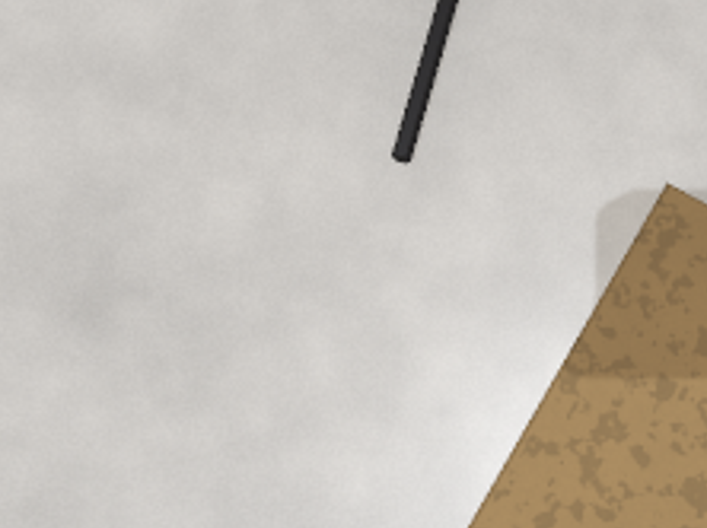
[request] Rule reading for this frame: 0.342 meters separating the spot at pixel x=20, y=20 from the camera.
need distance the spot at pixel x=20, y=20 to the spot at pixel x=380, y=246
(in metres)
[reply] 0.114 meters
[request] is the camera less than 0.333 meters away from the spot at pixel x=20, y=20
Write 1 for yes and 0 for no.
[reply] 0
